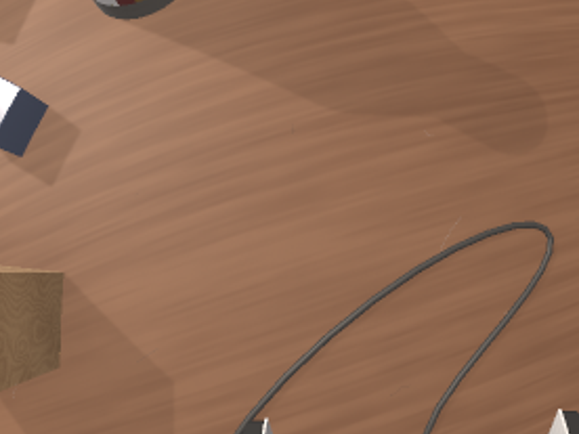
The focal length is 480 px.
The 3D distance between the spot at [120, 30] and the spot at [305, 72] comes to 10.4 centimeters.
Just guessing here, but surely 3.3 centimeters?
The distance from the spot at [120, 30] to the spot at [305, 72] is 10.4 centimeters.
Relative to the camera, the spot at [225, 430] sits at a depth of 20.9 centimeters.
